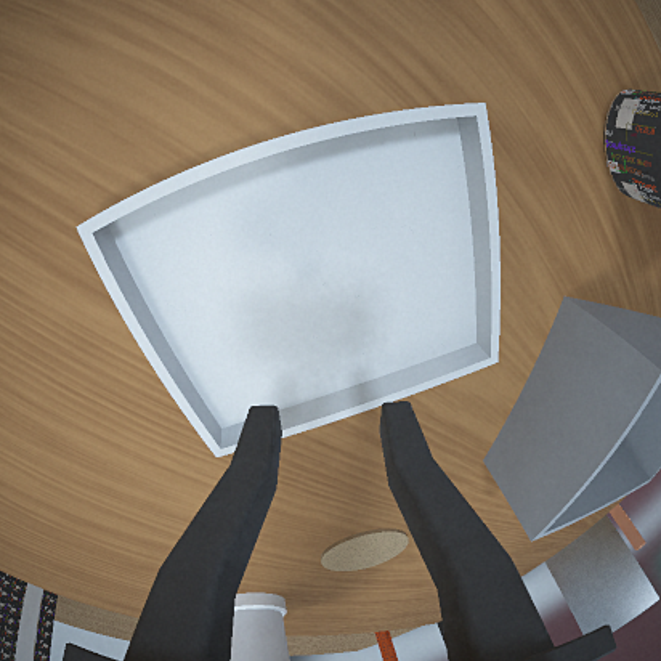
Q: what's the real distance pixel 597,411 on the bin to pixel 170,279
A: approximately 24 cm
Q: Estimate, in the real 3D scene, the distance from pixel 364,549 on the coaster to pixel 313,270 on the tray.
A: approximately 29 cm
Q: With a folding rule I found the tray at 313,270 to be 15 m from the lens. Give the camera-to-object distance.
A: About 15 cm, going by the photo. Is 15 m a typo?
